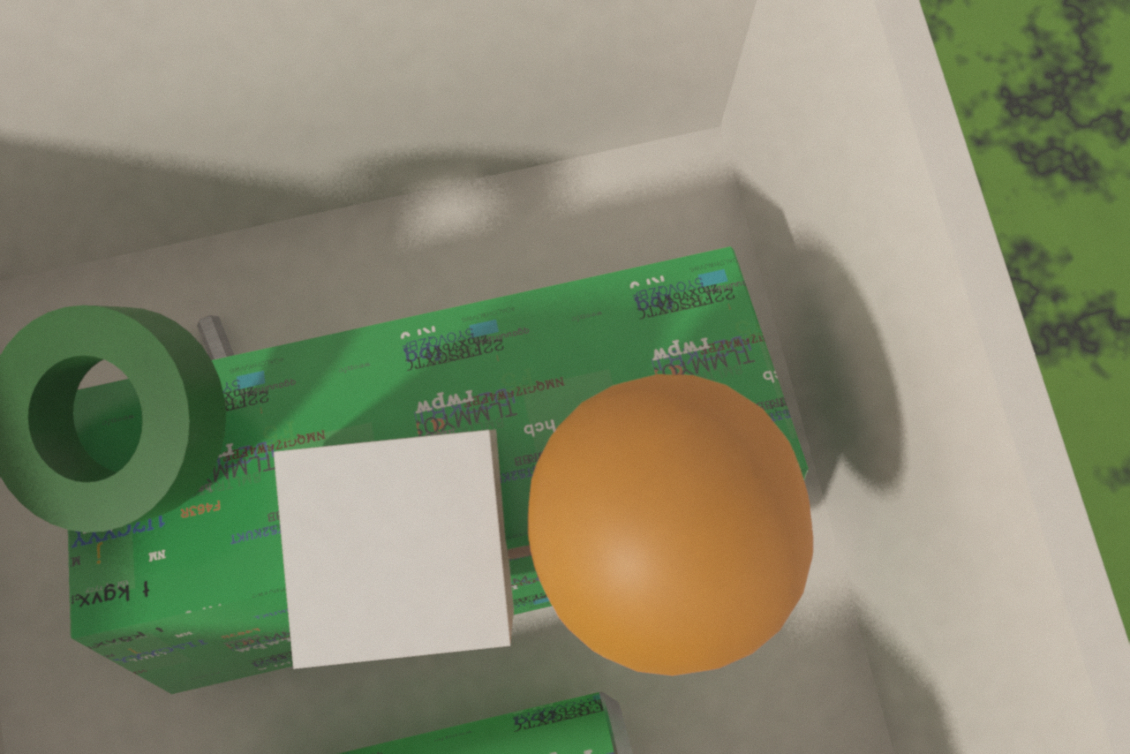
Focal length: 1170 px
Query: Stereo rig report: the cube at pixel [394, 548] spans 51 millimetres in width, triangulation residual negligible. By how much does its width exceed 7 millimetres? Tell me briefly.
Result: That comes to 44 millimetres.
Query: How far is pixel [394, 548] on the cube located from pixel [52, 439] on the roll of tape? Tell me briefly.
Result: Straight line: 105 millimetres.
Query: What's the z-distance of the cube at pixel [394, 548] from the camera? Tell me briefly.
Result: That's 270 millimetres.
